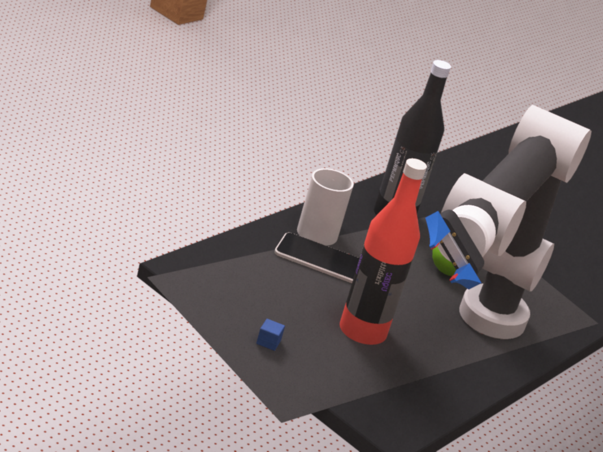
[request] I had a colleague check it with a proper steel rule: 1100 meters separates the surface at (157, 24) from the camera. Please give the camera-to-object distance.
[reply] That 1100 meters doesn't fit this picture. I'd estimate 4.38 meters.
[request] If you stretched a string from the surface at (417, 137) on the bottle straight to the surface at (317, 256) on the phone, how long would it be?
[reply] Just about 0.27 meters.
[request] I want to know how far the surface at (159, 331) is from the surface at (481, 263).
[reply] roughly 1.38 meters
